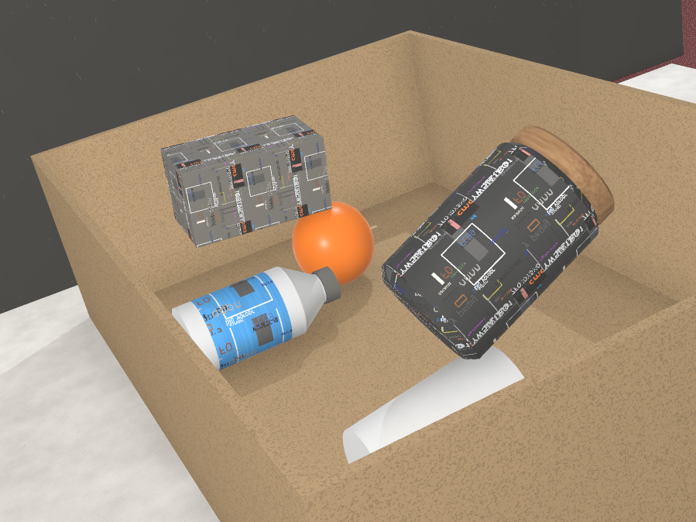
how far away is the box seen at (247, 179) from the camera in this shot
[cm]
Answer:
About 85 centimeters.
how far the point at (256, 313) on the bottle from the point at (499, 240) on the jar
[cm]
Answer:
About 29.1 centimeters.
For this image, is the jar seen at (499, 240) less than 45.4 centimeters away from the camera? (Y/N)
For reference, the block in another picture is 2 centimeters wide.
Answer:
N.
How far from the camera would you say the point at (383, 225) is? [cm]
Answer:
About 102.7 centimeters.
